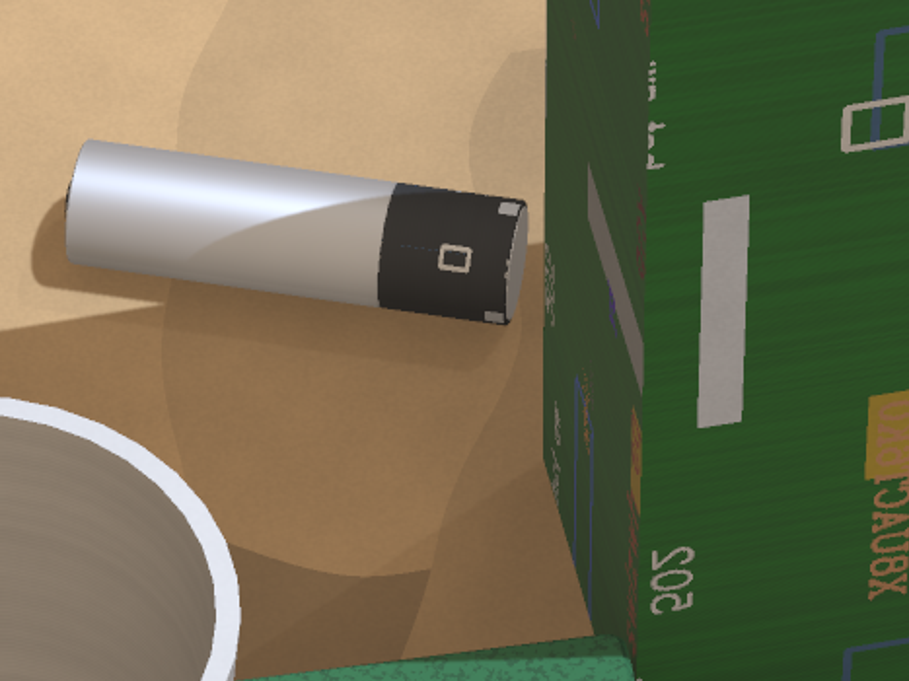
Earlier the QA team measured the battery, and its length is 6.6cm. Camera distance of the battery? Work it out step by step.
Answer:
Real size ≈ 6.6 cm (as stated)
Edge pixels: (68, 199), (524, 264)
Size in the image = sqrt((524 - 68)^2 + (264 - 199)^2) = 461 px
Focal length ≈ 8280 px
Depth = focal length * real size / size in the image = 8280 * 6.6 / 461 = 118.5 cm
